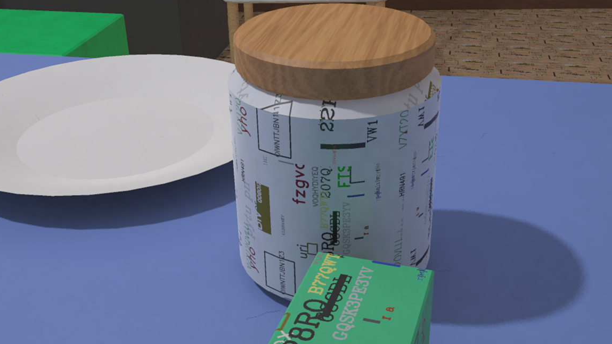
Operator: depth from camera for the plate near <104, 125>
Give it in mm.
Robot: approx. 478 millimeters
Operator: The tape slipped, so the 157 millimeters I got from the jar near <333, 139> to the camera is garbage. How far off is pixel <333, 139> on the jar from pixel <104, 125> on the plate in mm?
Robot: approx. 250 millimeters
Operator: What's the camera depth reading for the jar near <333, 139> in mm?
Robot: approx. 270 millimeters
